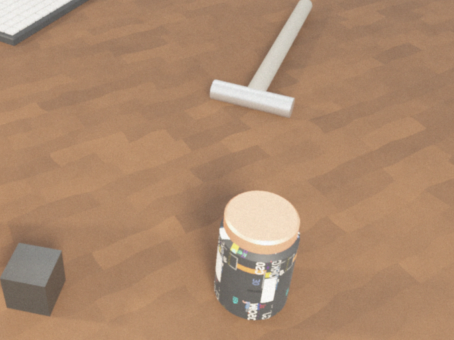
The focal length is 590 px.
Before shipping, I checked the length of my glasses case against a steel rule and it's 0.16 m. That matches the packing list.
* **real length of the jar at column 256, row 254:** 0.12 m
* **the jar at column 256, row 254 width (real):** 0.06 m
